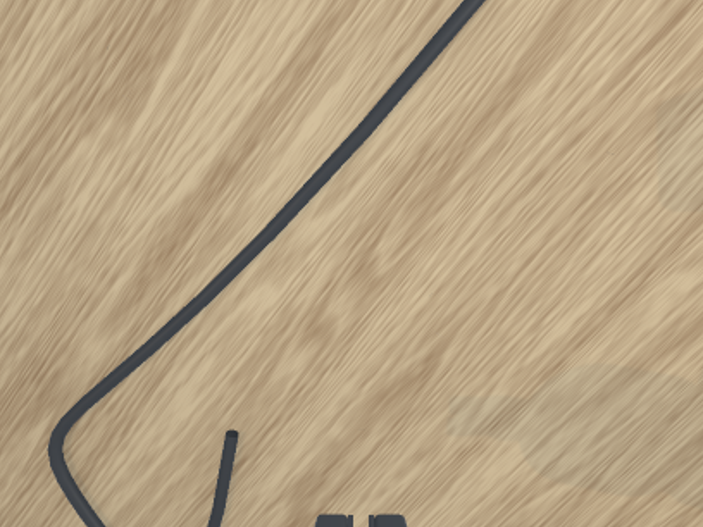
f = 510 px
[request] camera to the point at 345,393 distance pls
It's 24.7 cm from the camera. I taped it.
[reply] 24.7 cm.
